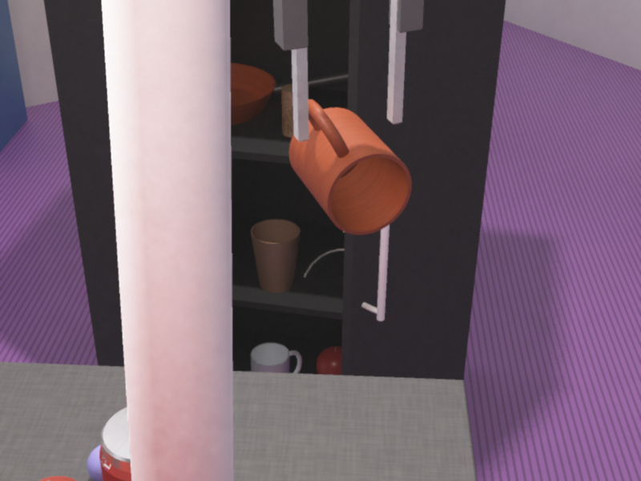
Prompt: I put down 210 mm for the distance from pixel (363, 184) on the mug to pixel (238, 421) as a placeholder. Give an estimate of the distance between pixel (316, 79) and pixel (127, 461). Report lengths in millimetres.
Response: Approximately 1048 mm.

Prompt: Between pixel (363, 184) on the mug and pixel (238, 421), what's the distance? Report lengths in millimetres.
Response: Roughly 330 mm in a straight line.

